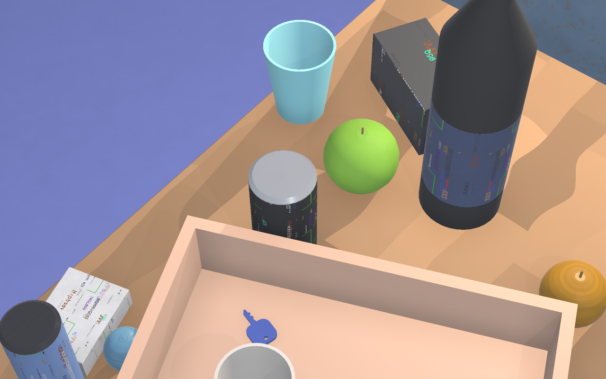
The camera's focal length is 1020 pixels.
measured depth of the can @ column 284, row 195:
95.8 centimeters
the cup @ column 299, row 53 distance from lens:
116.6 centimeters
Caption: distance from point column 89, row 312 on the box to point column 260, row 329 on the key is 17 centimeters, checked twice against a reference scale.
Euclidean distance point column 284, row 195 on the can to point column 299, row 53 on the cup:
26.9 centimeters
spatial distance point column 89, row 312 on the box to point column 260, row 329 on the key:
17 centimeters
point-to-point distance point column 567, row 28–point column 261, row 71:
138.5 centimeters
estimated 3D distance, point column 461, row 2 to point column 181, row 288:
59.1 centimeters
